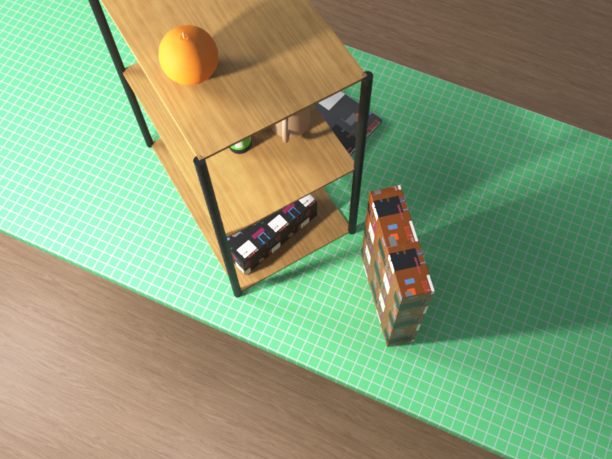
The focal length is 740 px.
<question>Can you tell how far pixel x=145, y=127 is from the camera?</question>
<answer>Somewhere near 1.588 metres.</answer>
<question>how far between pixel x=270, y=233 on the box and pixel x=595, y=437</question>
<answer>It's about 0.73 metres.</answer>
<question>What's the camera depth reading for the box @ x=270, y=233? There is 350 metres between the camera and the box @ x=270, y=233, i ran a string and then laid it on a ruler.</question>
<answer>Roughly 1.485 metres. The 350 metres figure must have the wrong number or unit.</answer>
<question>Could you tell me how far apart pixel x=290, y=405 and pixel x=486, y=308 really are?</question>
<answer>Just about 1.009 metres.</answer>
